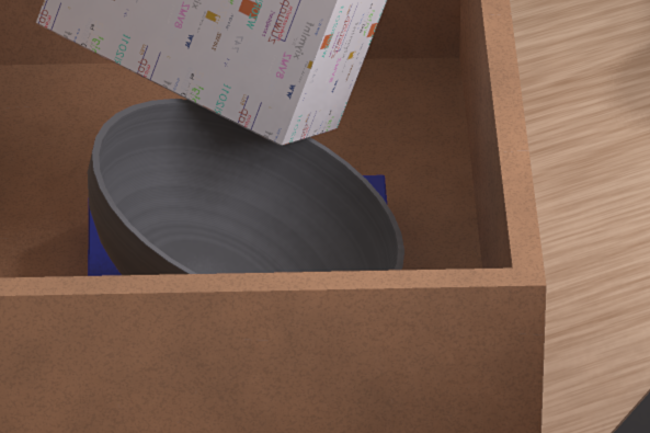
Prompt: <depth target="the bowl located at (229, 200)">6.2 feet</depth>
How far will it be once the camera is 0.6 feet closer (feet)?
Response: 5.6

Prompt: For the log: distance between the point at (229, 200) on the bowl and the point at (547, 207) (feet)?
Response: 0.6

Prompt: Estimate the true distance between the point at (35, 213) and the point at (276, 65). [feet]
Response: 0.6

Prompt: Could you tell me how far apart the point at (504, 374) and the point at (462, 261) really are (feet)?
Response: 0.7

